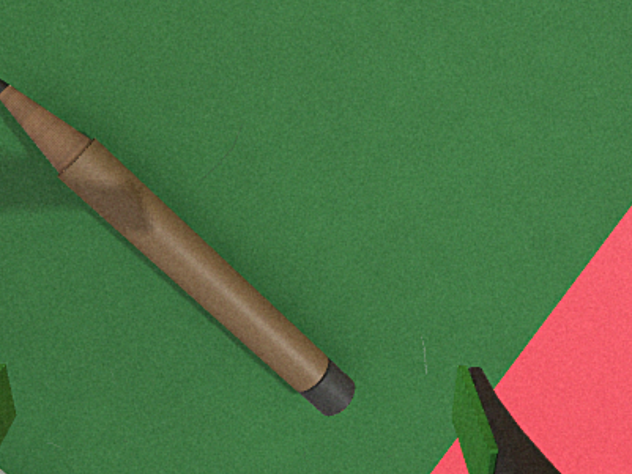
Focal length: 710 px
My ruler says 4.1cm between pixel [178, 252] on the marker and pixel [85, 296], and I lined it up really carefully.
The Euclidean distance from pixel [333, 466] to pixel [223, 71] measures 13.8cm.
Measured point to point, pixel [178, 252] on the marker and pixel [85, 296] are 4.1cm apart.
